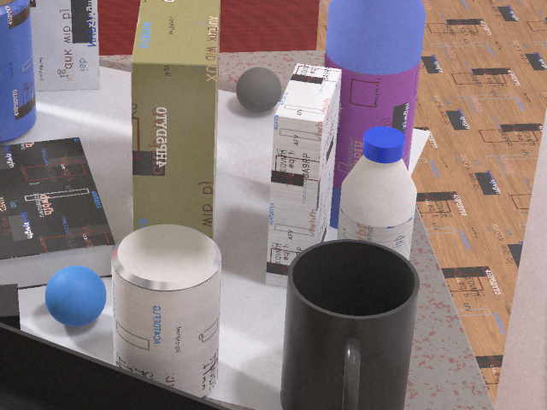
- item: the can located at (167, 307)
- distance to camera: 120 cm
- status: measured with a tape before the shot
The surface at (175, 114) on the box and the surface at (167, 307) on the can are 20 cm apart.
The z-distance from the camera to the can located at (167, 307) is 120 cm.
